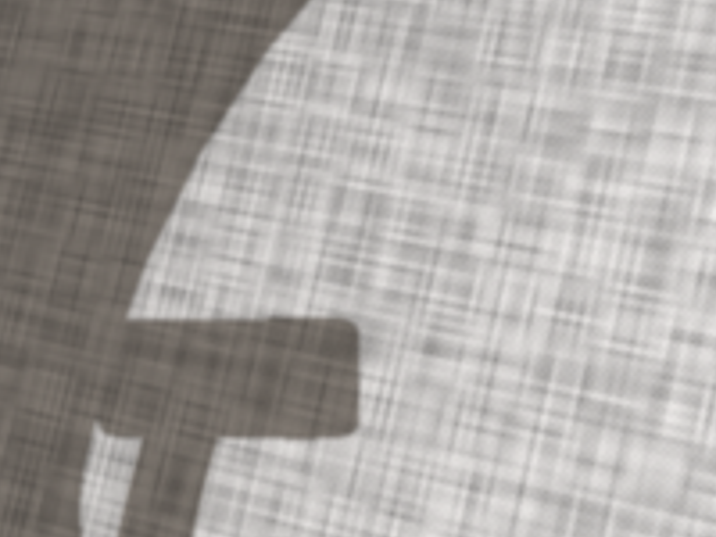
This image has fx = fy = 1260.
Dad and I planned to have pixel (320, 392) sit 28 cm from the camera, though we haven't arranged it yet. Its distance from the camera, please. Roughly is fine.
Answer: Approx. 37 cm.
